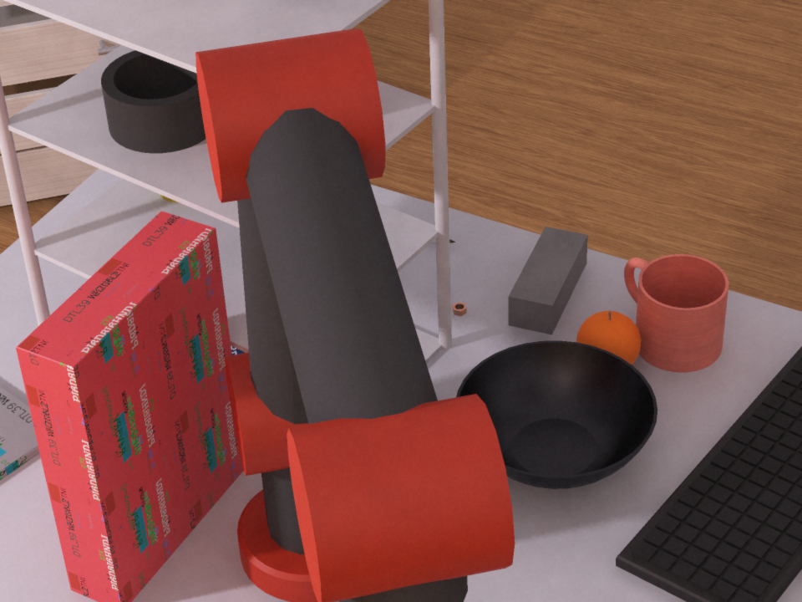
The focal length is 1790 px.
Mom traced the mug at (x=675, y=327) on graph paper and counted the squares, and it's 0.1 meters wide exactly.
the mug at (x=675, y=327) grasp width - 0.1 meters
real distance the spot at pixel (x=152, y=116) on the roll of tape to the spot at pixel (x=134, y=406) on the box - 0.3 meters
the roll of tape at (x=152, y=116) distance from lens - 1.82 meters
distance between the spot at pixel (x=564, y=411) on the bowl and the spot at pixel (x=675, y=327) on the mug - 0.16 meters
